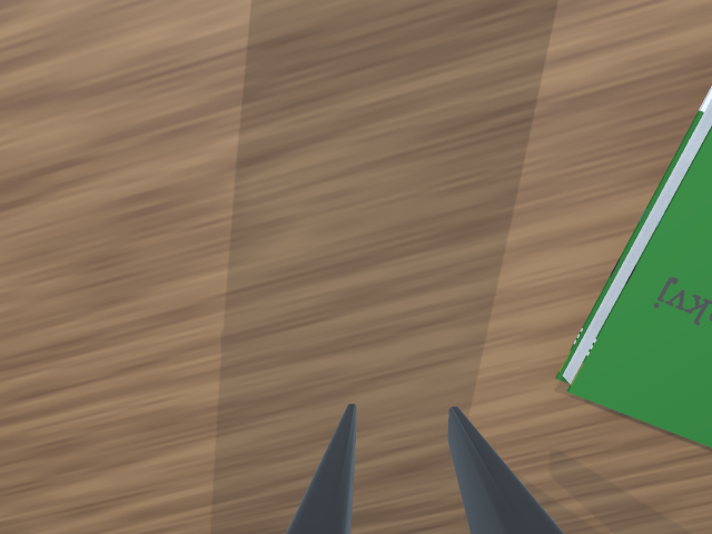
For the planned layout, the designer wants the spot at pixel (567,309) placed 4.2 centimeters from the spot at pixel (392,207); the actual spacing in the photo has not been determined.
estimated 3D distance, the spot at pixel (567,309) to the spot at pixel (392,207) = 7.4 centimeters
